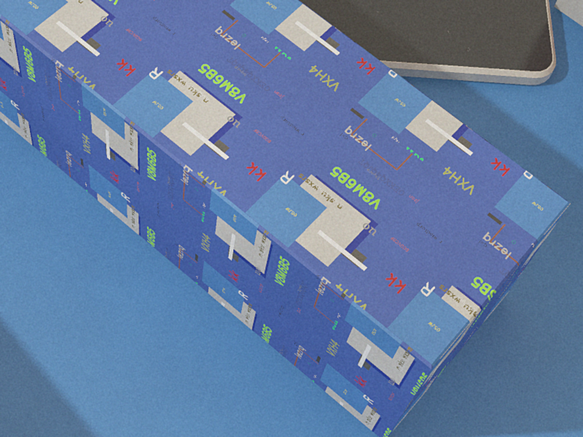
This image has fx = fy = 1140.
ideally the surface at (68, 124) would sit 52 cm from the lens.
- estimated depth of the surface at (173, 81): 35.1 cm
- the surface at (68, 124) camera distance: 37.8 cm
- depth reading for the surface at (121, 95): 34.6 cm
